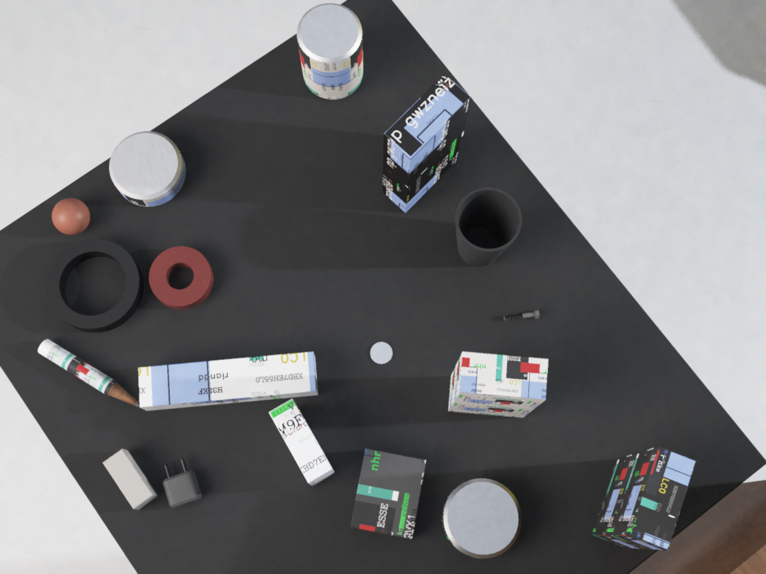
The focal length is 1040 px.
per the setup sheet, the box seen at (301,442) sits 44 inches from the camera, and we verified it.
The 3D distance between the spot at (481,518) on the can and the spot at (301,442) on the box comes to 8 inches.
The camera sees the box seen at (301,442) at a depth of 44 inches.
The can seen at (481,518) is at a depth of 45 inches.
